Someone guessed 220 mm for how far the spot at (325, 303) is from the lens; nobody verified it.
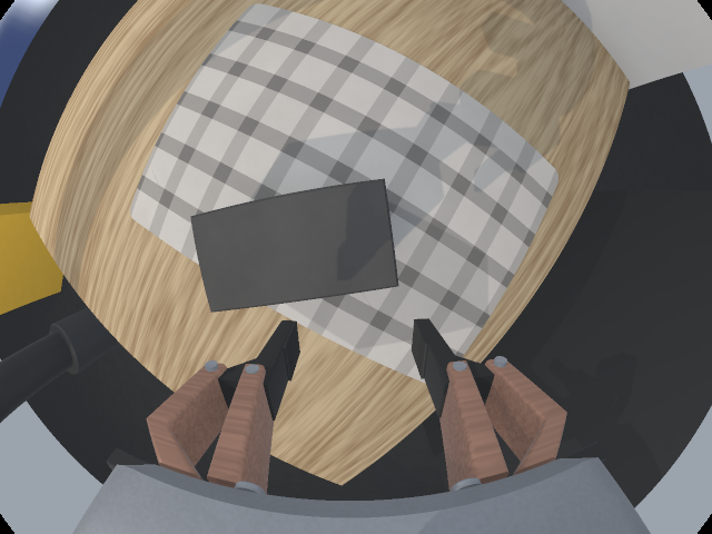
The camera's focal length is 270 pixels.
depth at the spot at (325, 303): 246 mm
